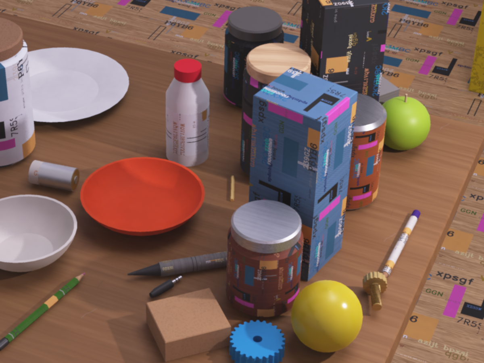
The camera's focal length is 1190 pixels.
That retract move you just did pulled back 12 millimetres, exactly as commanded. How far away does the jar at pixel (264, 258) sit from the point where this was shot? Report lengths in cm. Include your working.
Actual size ≈ 7.0 cm
Endpoints: (227, 257), (301, 260)
Size in the image = √((301 − 227)² + (260 − 257)²) = 74 px
Distance from the camera = focal length × actual size ÷ size in the image = 1190 × 7.0 ÷ 74 = 112.6 cm
